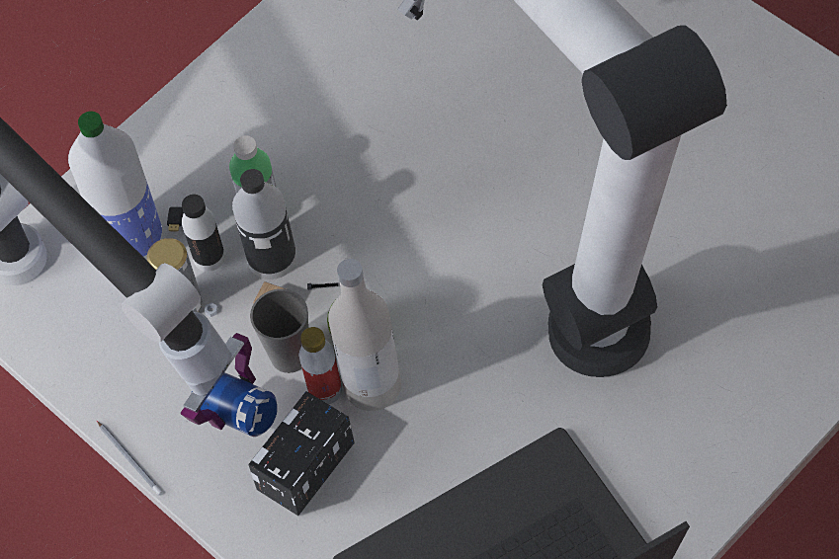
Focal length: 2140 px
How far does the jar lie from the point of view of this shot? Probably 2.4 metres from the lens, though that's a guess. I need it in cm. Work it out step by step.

Physical size ≈ 6.0 cm
Opposite edges: (230, 427), (251, 384)
Apparent size = √((251 - 230)² + (427 - 384)²) = 48 px
Distance from the camera = focal length · physical size / apparent size = 2140 · 6.0 / 48 = 267.5 cm
